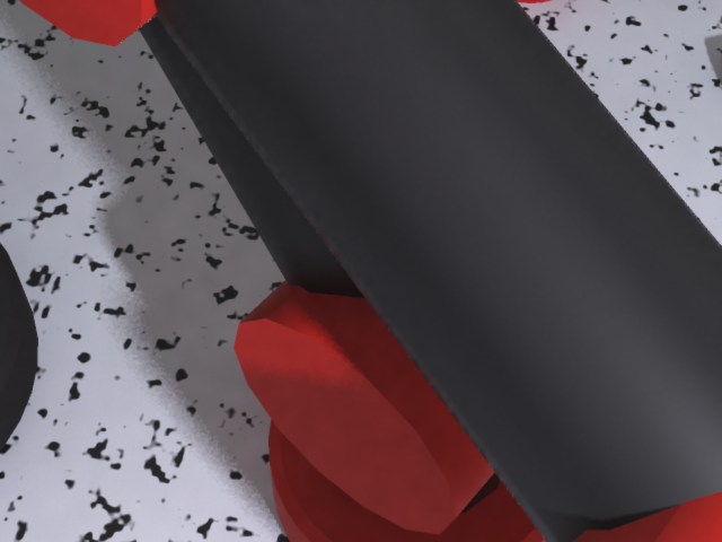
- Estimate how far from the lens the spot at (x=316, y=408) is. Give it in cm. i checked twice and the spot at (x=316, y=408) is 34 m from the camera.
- I think there's been a mix-up: it looks like 34 cm, not 34 m.
